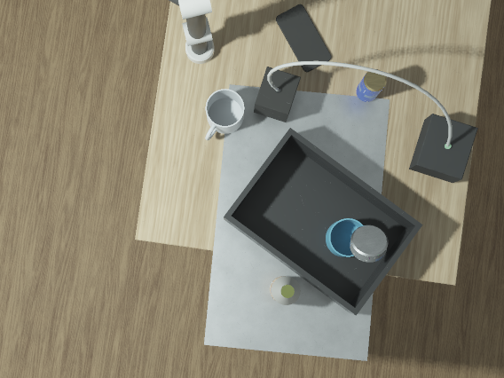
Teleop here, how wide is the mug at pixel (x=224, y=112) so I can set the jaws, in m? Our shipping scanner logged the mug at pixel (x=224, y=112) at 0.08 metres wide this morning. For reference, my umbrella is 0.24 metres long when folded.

0.08 metres wide.

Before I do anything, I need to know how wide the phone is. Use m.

0.07 metres wide.

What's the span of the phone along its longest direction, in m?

It's 0.13 metres long.

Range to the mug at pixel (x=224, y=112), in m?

It's 1.85 metres away.

